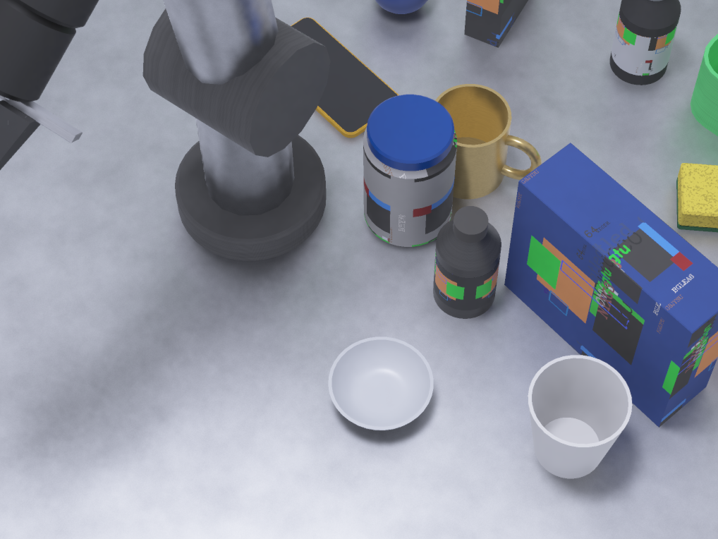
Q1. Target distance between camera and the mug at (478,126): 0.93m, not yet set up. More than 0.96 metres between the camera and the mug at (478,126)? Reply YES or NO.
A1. YES

